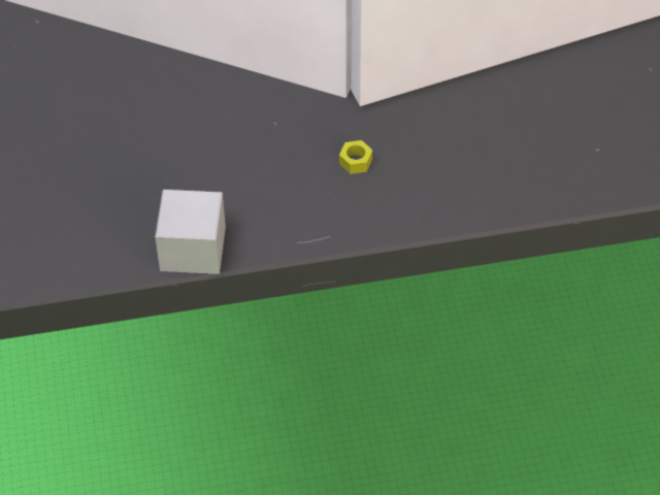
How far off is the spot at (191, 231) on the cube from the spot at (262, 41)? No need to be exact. I get 0.14 metres.
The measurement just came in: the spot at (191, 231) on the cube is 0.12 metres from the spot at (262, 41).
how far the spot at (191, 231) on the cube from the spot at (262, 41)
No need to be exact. That's given as 0.12 metres.
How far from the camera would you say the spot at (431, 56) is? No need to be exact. It's 0.81 metres away.
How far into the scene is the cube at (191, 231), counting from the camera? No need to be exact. The camera is 0.75 metres from the cube at (191, 231).
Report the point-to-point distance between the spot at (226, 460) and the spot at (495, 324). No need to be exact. 0.3 metres
